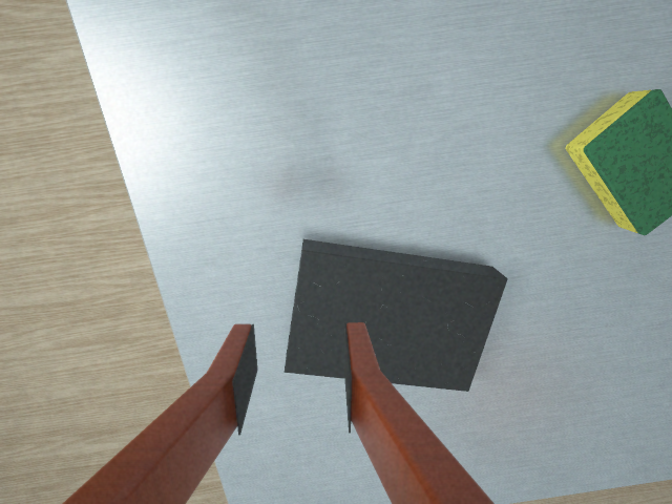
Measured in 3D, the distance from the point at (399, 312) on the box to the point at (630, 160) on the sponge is 7.6 in.
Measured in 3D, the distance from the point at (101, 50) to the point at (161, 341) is 37.5 in.
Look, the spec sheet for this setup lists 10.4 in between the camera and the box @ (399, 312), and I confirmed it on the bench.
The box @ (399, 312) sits 10.4 in from the camera.
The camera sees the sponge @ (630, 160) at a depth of 9.4 in.
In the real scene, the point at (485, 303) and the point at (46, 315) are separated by 41.7 in, point to point.
